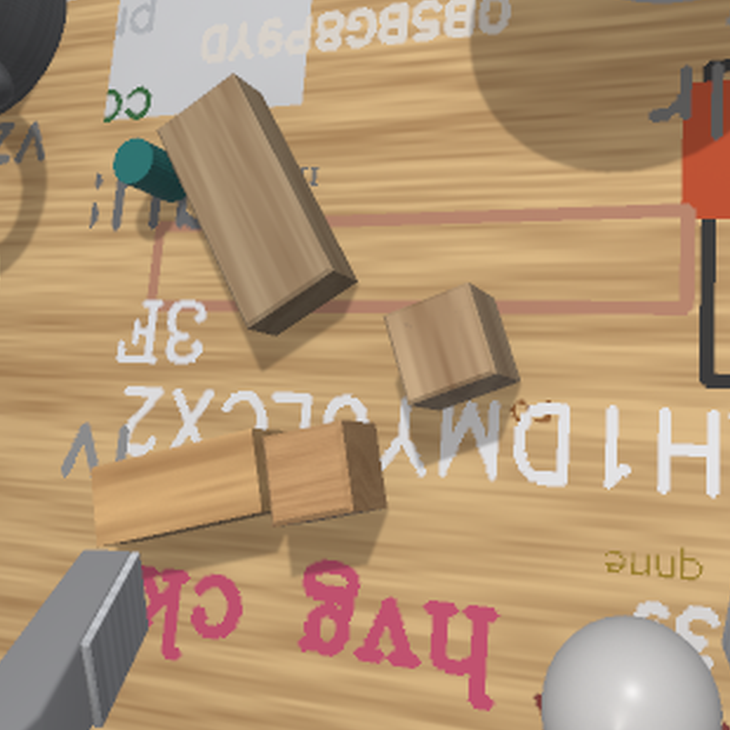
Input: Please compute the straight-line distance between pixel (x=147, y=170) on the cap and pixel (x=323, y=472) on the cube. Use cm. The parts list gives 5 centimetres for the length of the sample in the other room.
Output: 11.1
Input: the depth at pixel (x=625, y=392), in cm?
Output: 21.9
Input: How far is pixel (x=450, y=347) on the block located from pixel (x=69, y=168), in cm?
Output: 16.8
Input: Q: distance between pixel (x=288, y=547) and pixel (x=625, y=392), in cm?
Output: 10.7
